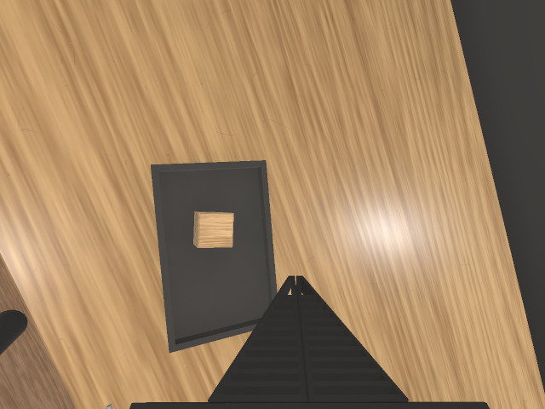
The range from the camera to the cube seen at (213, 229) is 0.293 metres.
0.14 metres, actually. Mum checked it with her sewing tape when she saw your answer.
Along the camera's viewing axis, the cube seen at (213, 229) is 0.14 metres out.
